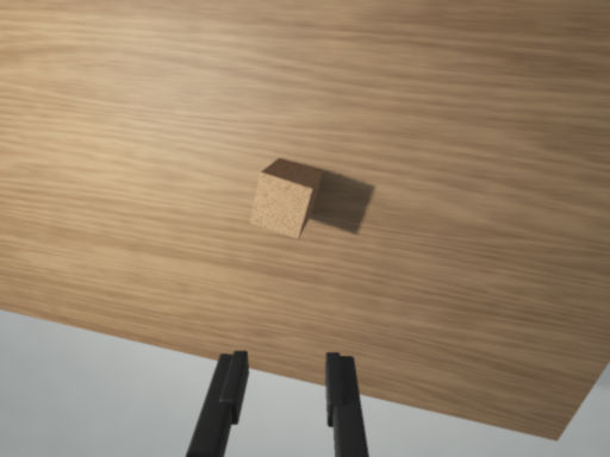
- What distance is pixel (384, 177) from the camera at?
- ~43.7 centimetres.
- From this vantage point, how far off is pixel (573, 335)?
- ~47.3 centimetres.
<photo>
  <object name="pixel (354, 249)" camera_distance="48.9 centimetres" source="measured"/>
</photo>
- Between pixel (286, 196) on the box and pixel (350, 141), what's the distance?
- ~11.8 centimetres.
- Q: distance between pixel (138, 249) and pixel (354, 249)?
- ~37.6 centimetres.
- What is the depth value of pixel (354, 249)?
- 48.9 centimetres.
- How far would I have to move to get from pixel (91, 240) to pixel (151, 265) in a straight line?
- ~12.1 centimetres.
